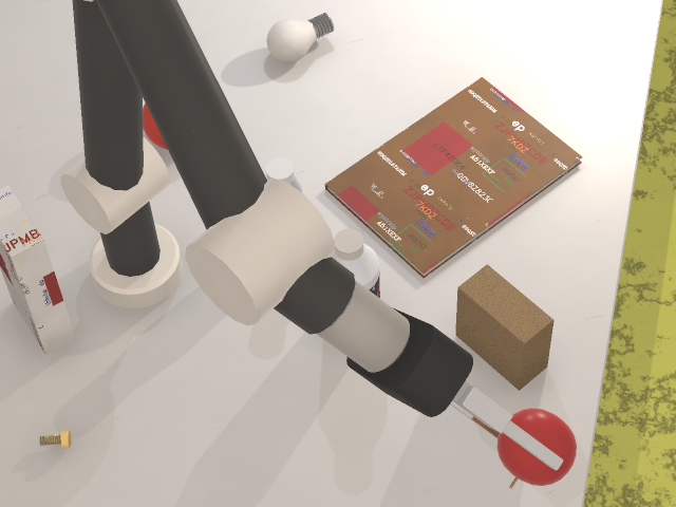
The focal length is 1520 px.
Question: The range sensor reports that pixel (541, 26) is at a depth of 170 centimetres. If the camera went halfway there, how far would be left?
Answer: Going by the figure you gave, it's 85 centimetres.

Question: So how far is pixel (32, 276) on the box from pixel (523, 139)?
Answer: 54 centimetres

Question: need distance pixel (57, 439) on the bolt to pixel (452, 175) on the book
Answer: It comes to 48 centimetres.

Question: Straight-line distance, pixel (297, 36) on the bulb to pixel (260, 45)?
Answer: Straight line: 7 centimetres.

